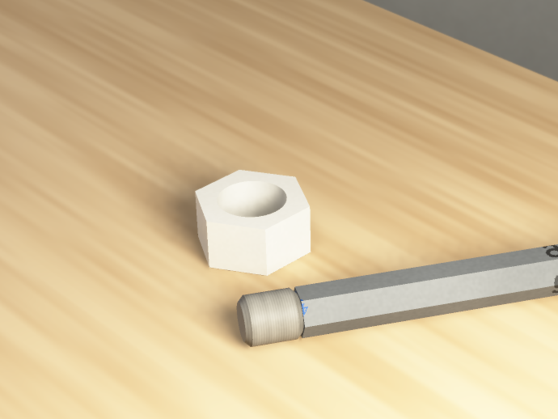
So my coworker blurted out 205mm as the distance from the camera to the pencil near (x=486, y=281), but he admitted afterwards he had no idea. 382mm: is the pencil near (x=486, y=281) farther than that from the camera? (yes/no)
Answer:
no
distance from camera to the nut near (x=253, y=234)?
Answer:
~278mm
